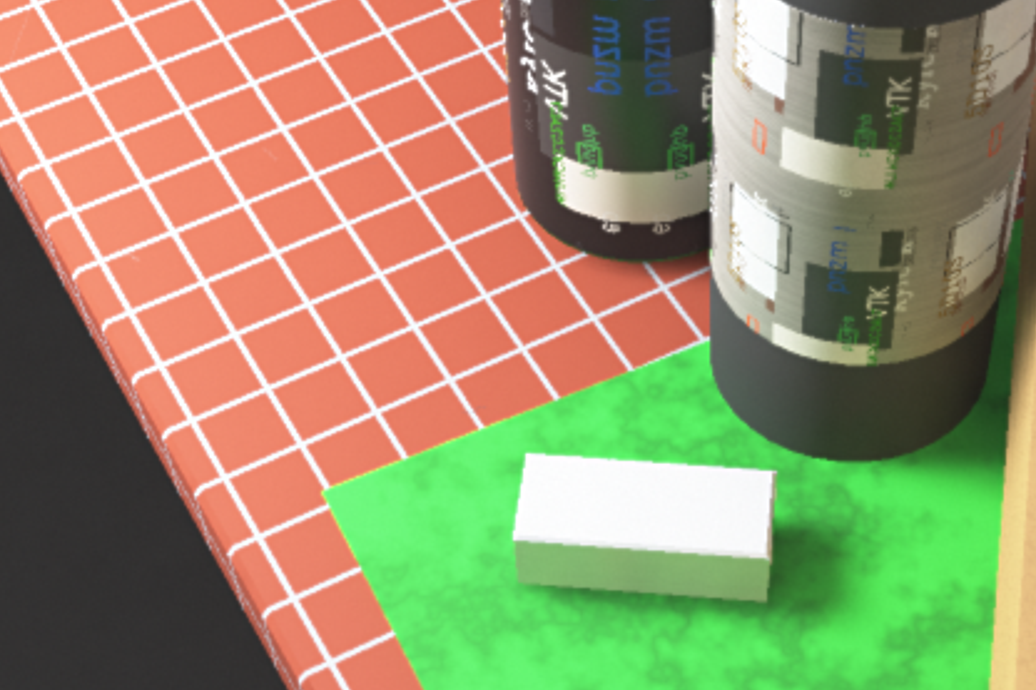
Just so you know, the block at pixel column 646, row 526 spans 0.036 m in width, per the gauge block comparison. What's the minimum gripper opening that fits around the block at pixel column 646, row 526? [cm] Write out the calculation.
Physical span = 3.6 cm (as stated)
There's nothing to calculate: the width is 3.6 cm.
